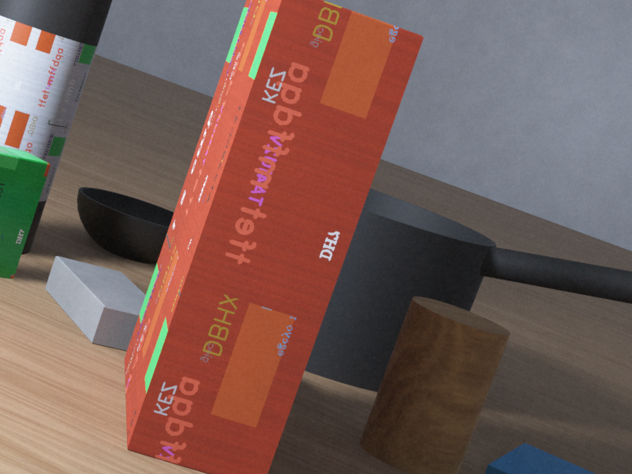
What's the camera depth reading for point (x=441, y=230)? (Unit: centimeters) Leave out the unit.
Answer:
110
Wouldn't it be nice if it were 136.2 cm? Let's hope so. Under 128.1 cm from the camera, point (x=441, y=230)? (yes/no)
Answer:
Yes.
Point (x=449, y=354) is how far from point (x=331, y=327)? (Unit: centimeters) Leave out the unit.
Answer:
17.6
